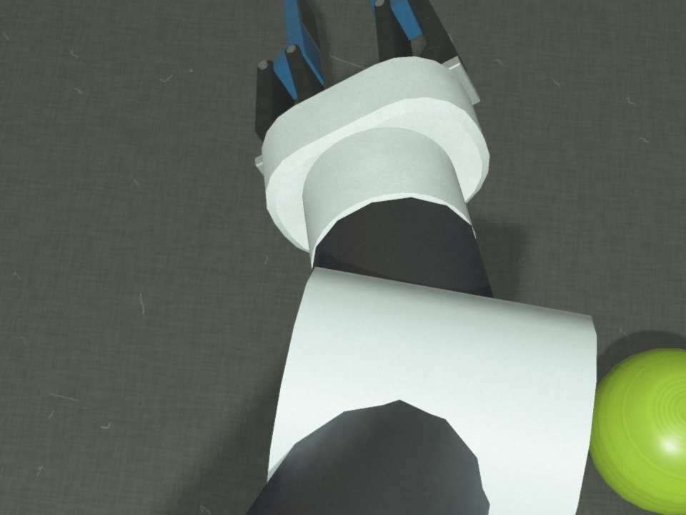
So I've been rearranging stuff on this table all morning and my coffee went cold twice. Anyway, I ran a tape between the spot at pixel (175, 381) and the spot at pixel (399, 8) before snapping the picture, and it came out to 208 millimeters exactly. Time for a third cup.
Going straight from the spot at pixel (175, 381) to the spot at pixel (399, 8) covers 208 millimeters.
